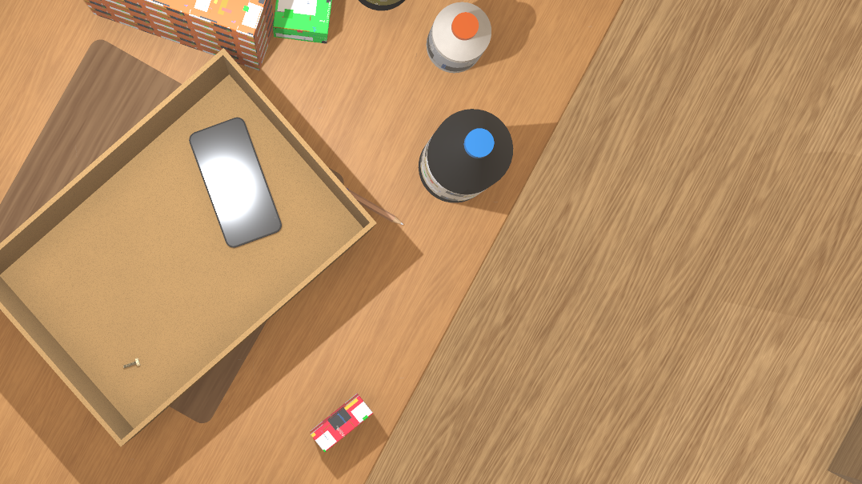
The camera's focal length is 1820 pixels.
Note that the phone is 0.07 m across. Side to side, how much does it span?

0.07 m

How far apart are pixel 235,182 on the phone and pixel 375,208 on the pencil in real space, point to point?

0.17 m

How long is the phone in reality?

0.14 m.

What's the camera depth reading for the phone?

The camera is 2.15 m from the phone.

